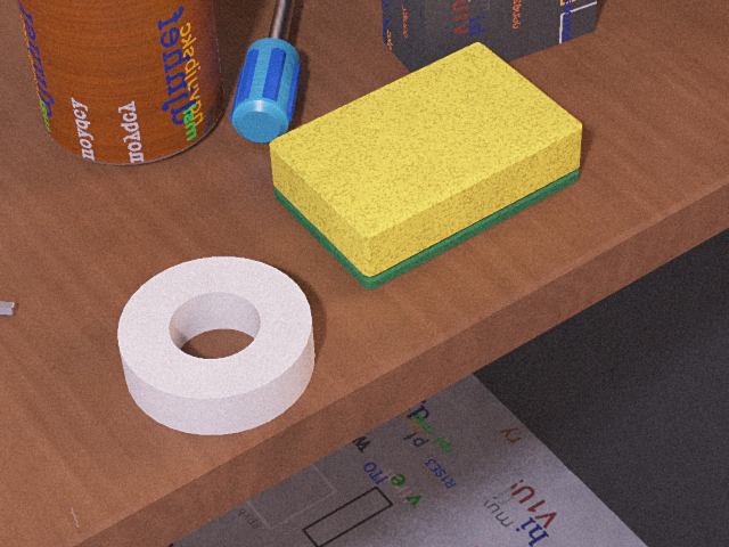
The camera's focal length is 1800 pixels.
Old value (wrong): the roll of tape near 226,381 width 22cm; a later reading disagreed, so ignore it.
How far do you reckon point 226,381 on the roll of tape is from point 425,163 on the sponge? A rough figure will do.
12cm
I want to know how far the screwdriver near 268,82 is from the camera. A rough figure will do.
71cm
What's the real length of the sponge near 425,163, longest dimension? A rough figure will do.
11cm
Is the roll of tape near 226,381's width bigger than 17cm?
no
